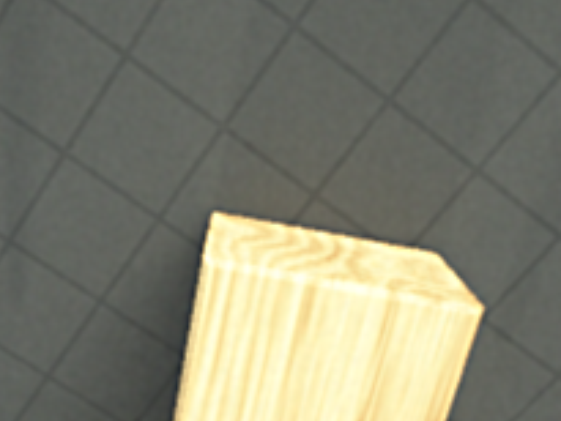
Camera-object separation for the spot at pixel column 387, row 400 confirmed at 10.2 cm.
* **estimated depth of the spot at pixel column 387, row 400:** 10.2 cm
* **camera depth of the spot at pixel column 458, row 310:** 9.9 cm
